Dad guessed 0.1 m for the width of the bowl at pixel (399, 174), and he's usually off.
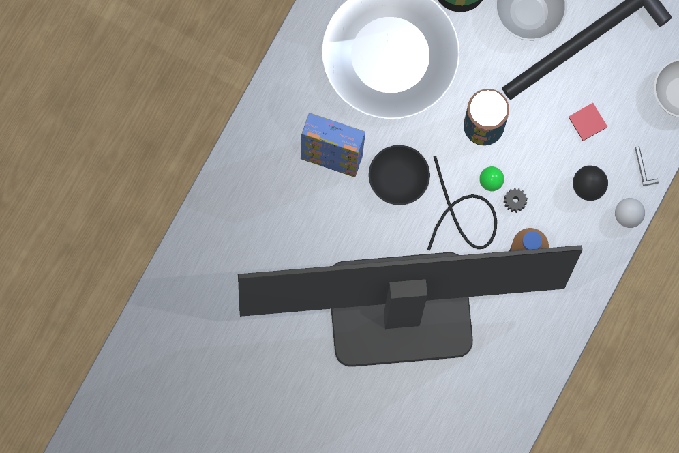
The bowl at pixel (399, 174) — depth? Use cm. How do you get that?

Real size: about 9.7 cm
Edge pixels: (369, 174), (429, 174)
Size in pixels = 429 - 369 = 60 px
Focal length: about 3400 px
Distance = focal length * real size / size in pixels = 3400 * 9.7 / 60 = 549.7 cm
